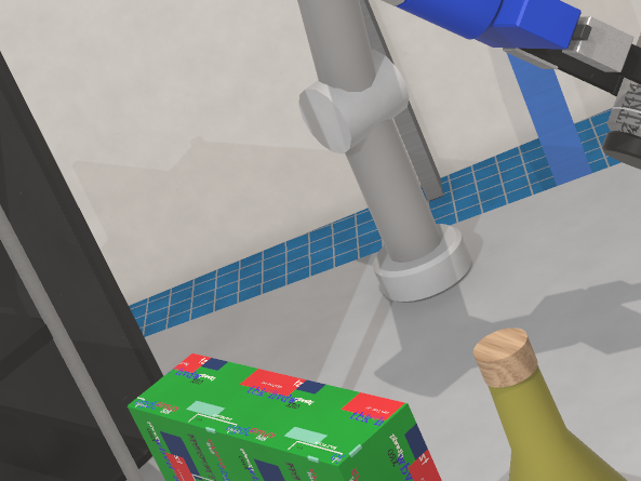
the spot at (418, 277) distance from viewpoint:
1.7 metres.
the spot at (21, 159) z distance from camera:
1.35 metres.
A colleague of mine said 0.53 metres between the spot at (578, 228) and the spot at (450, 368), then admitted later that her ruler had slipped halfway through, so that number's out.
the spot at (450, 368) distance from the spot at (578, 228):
0.22 metres.
